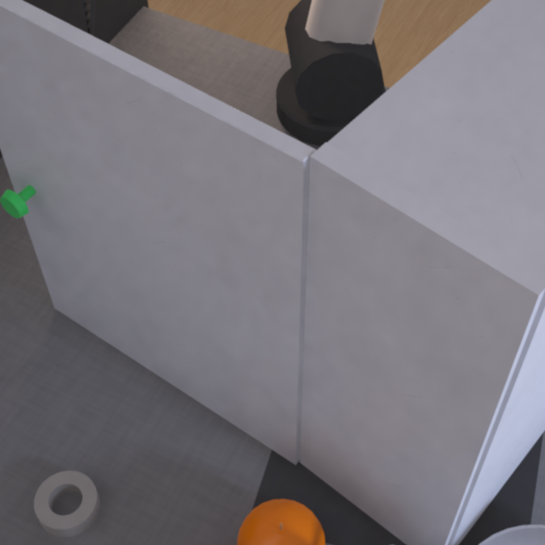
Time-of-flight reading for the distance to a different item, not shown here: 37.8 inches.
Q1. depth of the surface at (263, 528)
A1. 32.3 inches

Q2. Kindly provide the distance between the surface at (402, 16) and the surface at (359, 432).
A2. 85.9 inches

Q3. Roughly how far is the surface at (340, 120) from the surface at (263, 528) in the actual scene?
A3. 21.8 inches

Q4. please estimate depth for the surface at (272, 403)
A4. 34 inches

